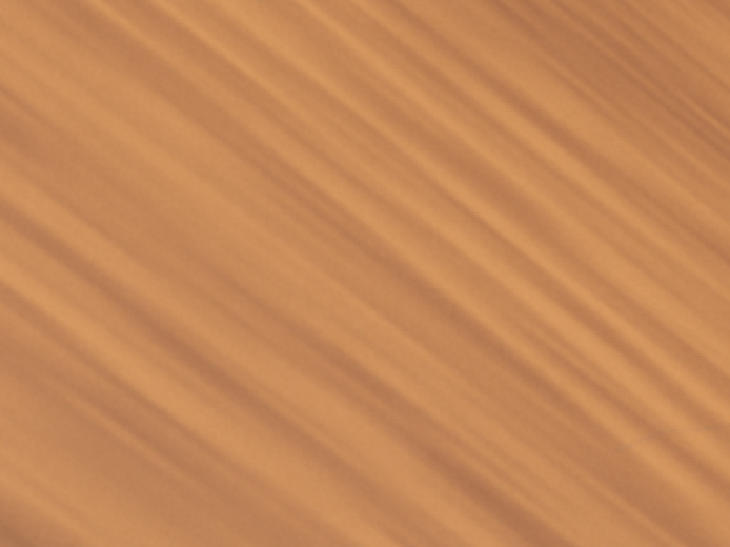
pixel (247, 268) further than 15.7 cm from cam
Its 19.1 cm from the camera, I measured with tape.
Yep
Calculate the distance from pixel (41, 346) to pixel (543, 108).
Around 8.2 cm
